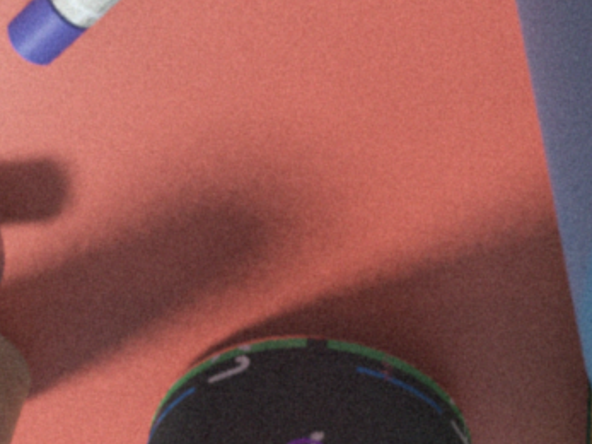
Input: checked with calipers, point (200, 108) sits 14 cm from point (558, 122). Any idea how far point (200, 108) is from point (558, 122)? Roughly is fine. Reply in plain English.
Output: It comes to 14 cm.
